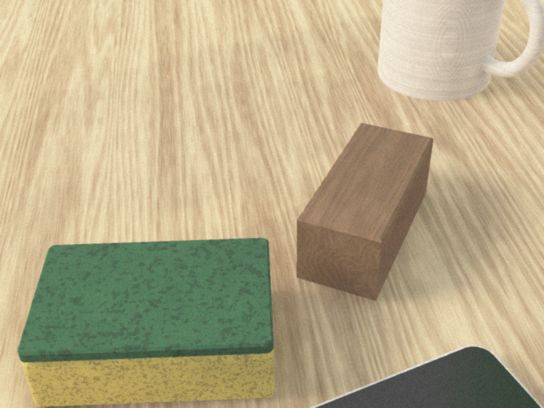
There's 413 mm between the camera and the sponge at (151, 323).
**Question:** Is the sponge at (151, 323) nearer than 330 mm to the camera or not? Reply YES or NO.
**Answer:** NO

